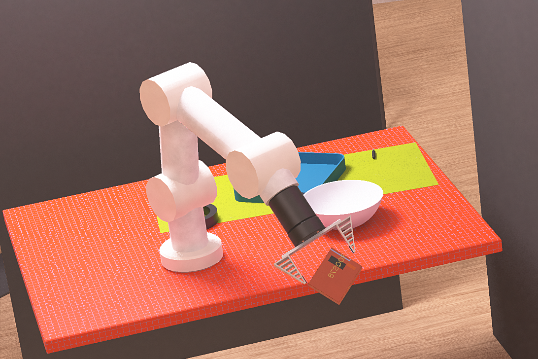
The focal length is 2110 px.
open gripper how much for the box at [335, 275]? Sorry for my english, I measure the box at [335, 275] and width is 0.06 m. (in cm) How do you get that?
Real span: about 6.0 cm (your figure)
So the width is 6.0 cm.
